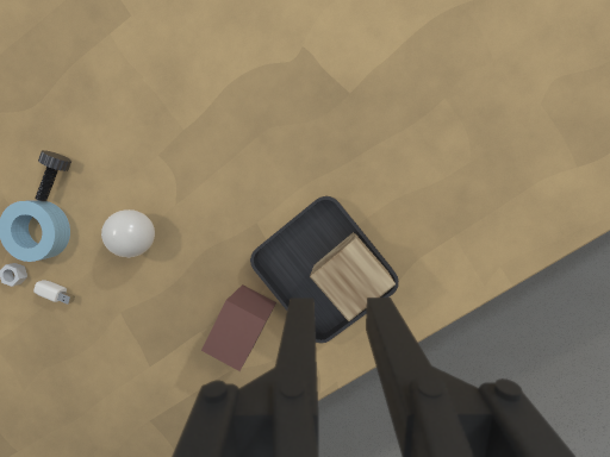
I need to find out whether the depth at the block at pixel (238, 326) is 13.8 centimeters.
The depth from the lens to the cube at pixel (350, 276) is 27.3 centimeters.
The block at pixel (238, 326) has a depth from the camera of 28.8 centimeters.
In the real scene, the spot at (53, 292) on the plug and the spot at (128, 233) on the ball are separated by 11.7 centimeters, point to point.
